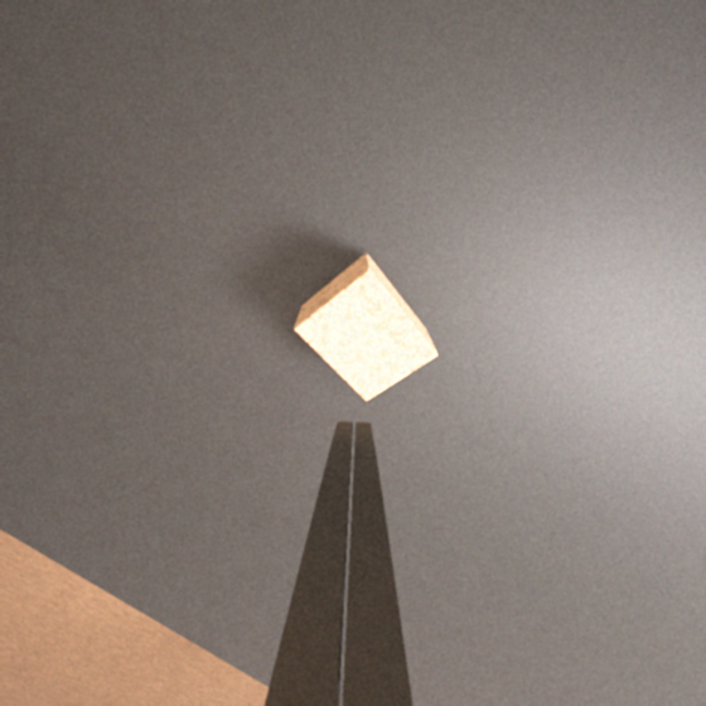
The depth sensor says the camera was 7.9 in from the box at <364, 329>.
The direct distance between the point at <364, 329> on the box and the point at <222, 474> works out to 9.1 in.
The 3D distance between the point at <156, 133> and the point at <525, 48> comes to 8.1 in.
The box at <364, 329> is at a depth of 7.9 in.
